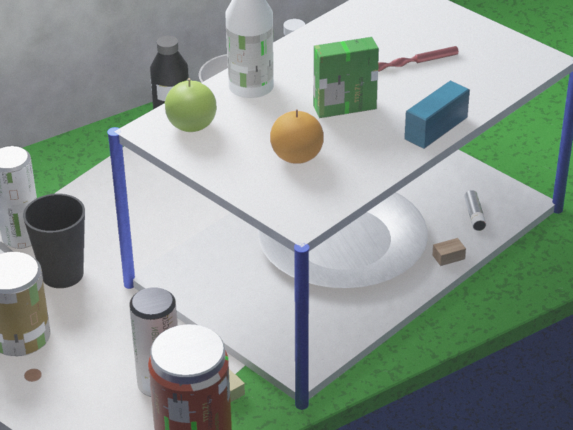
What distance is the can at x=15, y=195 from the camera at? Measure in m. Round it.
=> 1.9 metres
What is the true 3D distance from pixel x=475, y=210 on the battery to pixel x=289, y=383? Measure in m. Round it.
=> 0.4 metres
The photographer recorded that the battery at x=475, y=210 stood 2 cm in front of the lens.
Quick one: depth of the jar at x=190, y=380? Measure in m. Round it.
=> 1.6 metres
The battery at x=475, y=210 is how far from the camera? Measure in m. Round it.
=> About 2 metres, going by the photo. Is 2 cm a typo?
